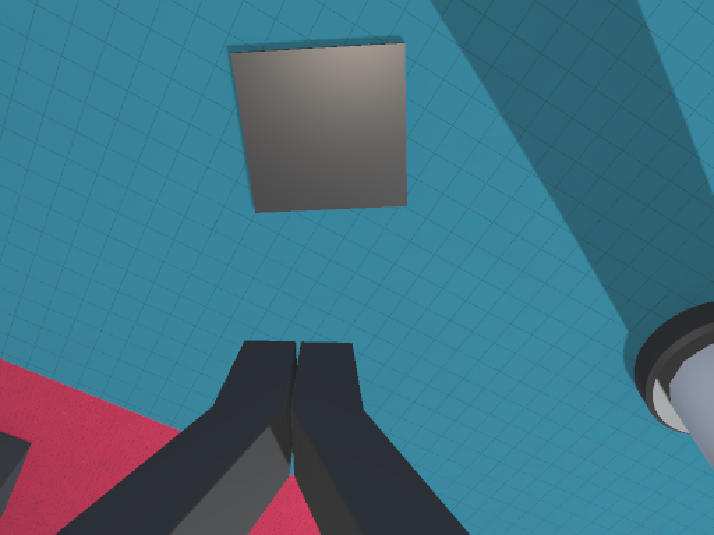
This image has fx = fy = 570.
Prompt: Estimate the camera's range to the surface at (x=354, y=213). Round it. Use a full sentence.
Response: The depth of the surface at (x=354, y=213) is 30cm.

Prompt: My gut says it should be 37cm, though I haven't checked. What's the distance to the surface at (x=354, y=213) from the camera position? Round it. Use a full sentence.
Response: Relative to the camera, the surface at (x=354, y=213) sits at a depth of 30cm.

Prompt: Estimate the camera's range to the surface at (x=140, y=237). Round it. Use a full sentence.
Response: The depth at the surface at (x=140, y=237) is 31cm.

